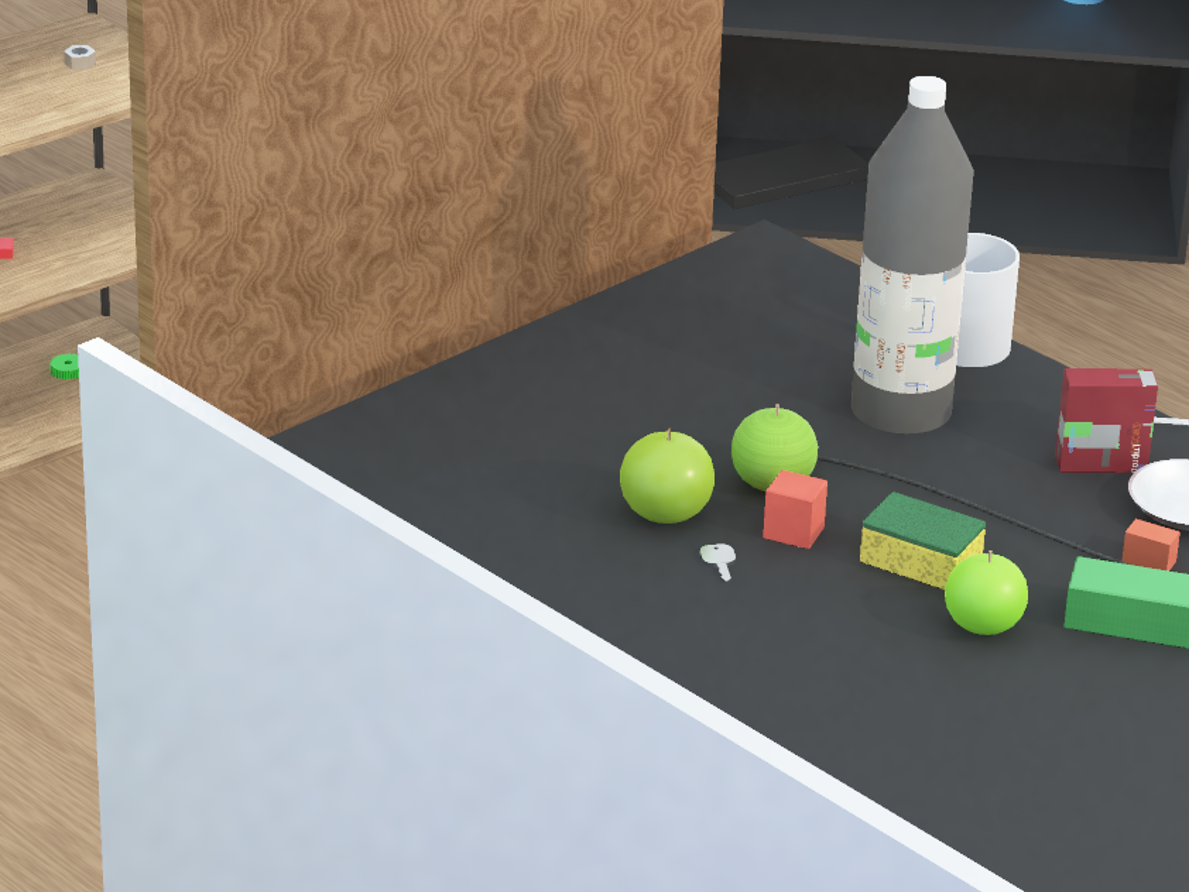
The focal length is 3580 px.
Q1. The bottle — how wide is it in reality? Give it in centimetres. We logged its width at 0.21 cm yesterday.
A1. 0.21 cm can't be right. It looks like about 9 cm.

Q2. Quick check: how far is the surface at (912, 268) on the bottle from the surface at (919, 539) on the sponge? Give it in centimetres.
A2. 26 cm

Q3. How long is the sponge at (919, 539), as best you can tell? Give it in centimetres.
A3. 9 cm

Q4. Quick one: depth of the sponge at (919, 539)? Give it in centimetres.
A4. 285 cm

